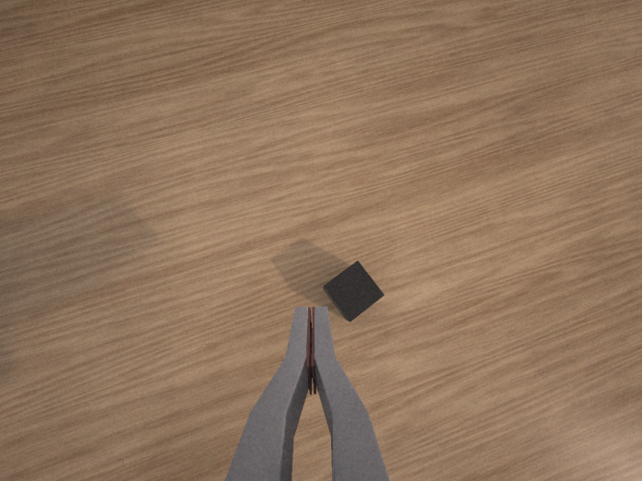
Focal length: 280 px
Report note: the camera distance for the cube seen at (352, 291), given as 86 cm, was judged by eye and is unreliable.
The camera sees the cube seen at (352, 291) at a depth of 16.6 cm.
